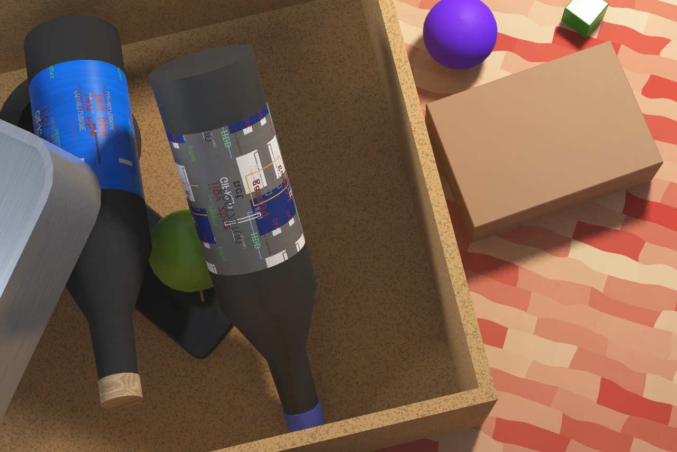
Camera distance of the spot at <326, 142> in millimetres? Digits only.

1073

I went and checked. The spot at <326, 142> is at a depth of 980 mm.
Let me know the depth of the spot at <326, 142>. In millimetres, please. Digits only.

980

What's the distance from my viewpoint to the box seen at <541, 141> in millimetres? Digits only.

927

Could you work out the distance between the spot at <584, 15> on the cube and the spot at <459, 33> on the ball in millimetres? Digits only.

106

